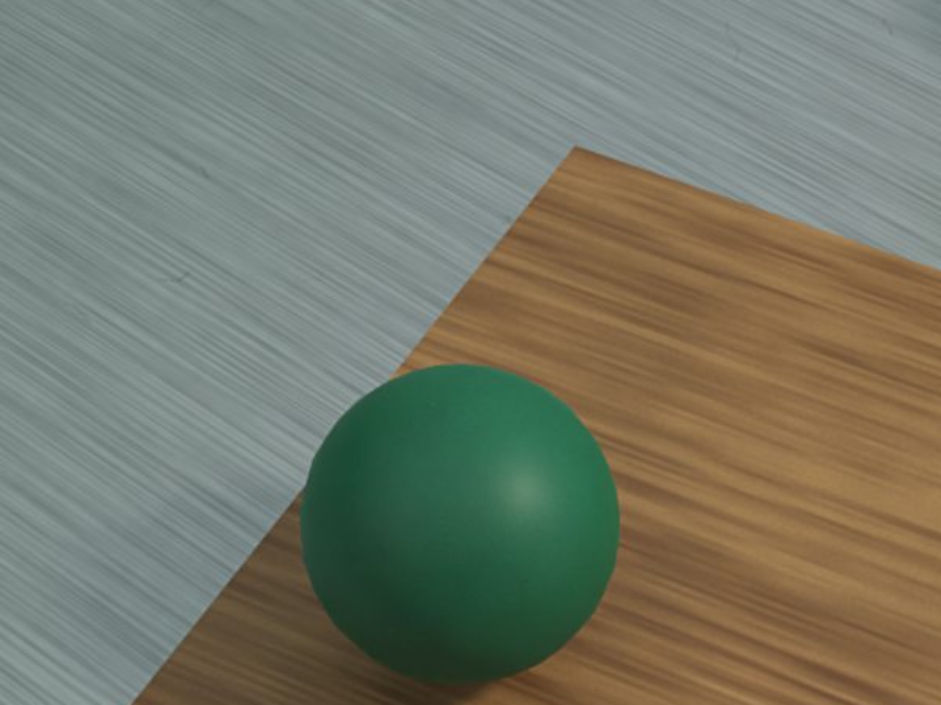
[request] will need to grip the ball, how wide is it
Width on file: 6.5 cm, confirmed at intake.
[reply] 6.5 cm
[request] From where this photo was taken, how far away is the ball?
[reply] 58 cm
